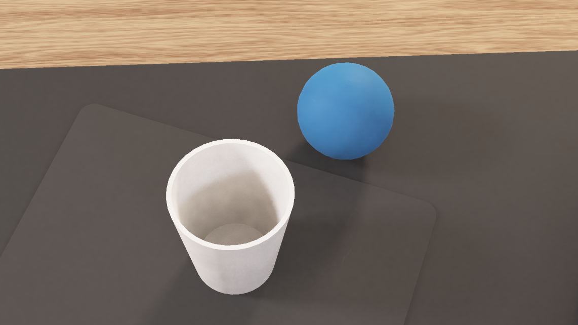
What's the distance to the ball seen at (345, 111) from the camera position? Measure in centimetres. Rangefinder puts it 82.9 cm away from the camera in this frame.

82.9 cm

